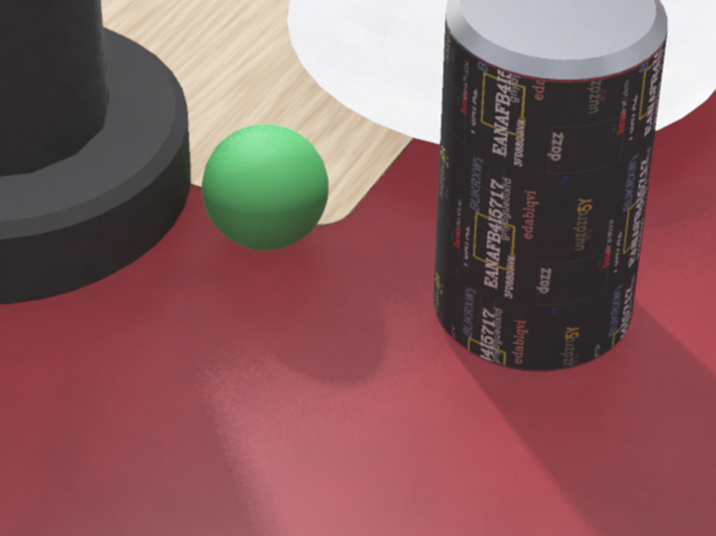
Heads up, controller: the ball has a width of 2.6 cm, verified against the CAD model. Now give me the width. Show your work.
Actual size = 2.6 cm (from the question)
Answer: 2.6 cm
